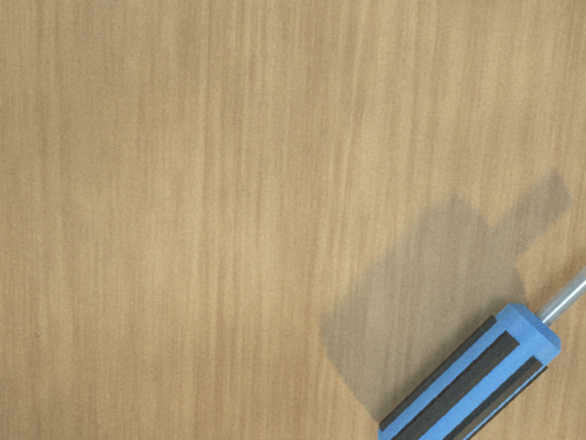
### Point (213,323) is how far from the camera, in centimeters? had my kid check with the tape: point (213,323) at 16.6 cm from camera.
16.6 cm

